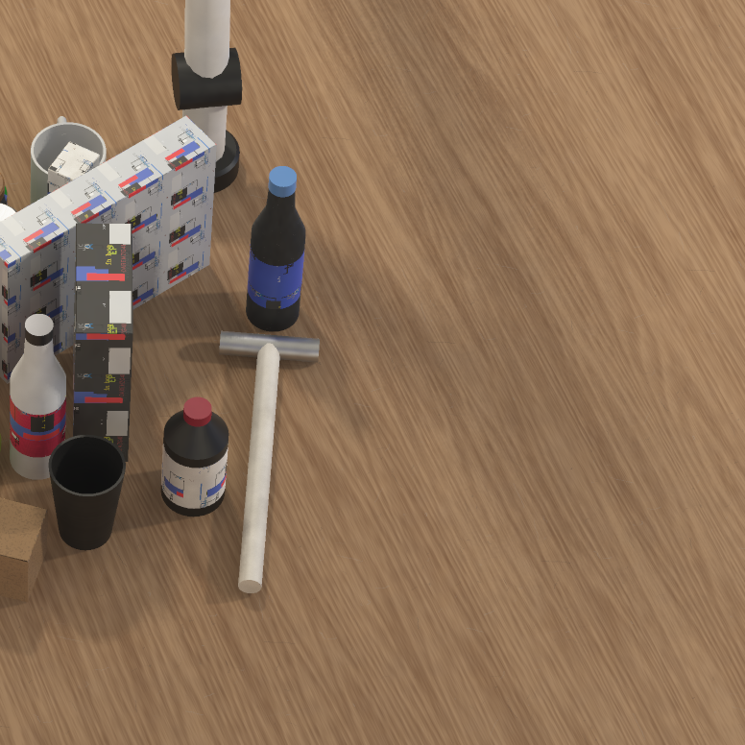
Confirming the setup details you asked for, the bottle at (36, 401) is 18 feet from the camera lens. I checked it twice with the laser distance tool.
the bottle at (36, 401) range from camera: 18 feet.
